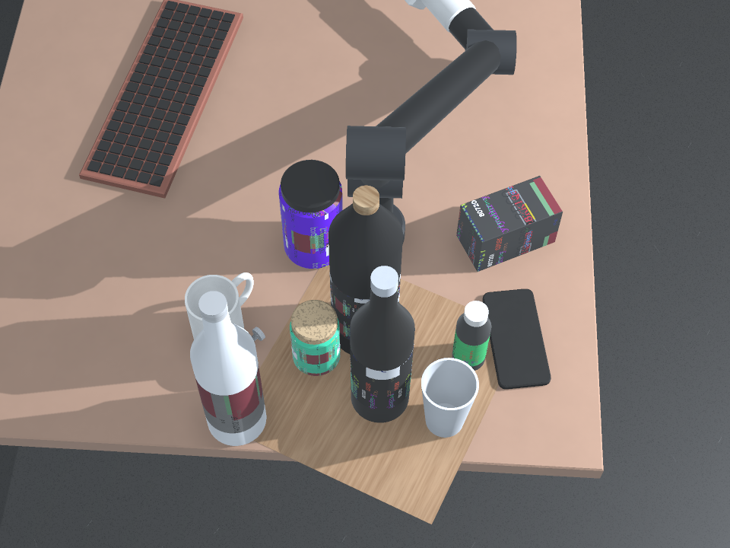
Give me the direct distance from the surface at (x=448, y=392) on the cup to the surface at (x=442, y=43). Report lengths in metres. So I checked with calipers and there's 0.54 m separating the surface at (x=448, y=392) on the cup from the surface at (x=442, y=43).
0.54 m
